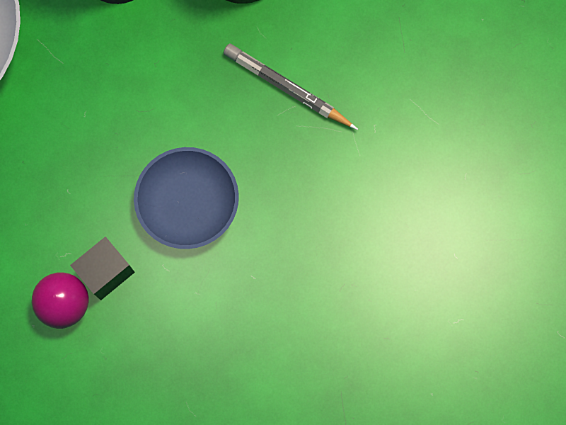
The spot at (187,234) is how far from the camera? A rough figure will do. ~0.83 metres
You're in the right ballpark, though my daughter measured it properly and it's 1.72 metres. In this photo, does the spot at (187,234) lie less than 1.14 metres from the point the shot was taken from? no
